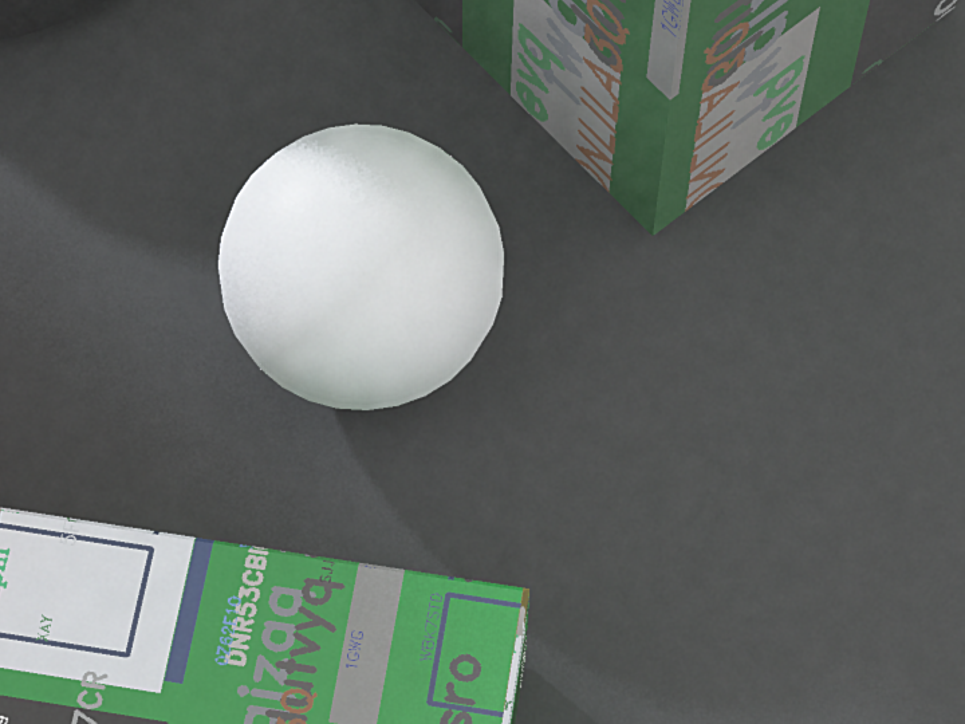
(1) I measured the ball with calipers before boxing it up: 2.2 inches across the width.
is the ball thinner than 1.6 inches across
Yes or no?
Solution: No.
